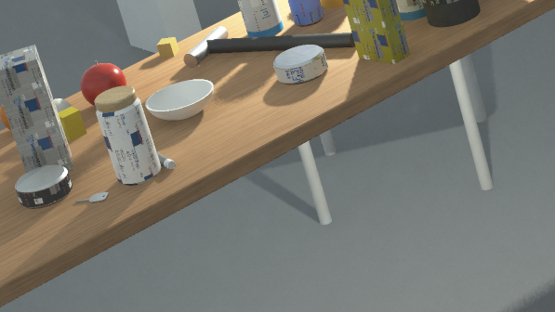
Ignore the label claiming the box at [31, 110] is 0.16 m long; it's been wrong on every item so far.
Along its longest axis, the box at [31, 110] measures 0.19 m.
